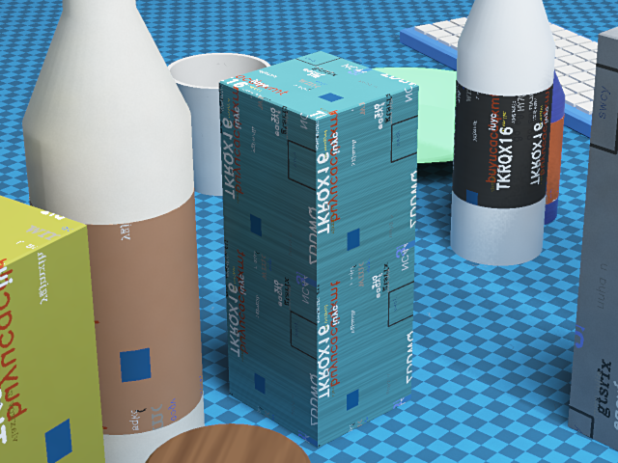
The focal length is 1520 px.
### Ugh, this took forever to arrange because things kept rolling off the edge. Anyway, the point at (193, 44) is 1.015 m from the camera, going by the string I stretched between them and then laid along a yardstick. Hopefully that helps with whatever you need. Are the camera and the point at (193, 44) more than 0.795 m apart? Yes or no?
Yes

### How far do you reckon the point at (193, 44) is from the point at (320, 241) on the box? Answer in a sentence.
The 3D distance between the point at (320, 241) on the box and the point at (193, 44) comes to 0.497 m.

